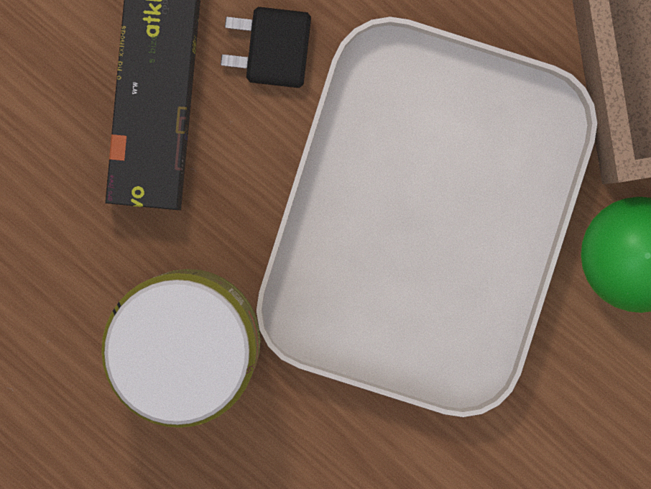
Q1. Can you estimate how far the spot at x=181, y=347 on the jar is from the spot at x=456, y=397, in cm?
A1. about 20 cm

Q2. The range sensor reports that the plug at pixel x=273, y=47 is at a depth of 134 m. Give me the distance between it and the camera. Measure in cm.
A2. It looks closer to 134 cm, so I'd double-check that 134 m.

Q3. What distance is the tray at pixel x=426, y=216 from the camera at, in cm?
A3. about 135 cm

